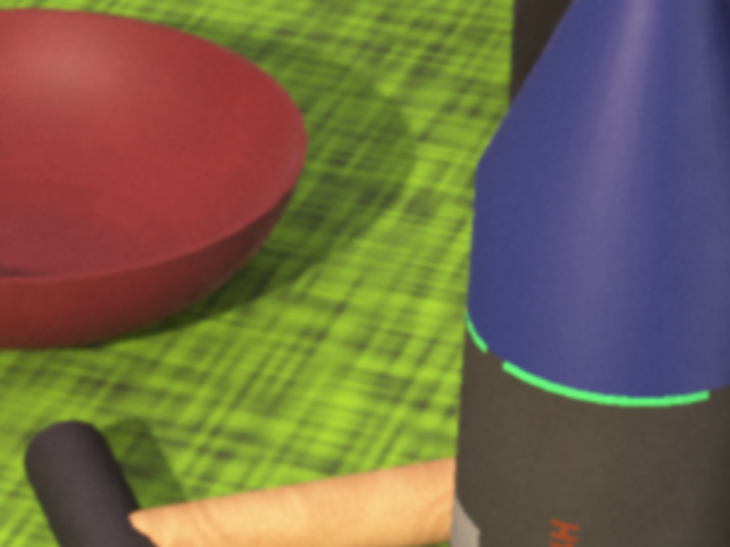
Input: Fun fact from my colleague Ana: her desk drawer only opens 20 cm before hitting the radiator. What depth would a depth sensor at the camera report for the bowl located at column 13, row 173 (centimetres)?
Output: Estimated at 105.7 cm.
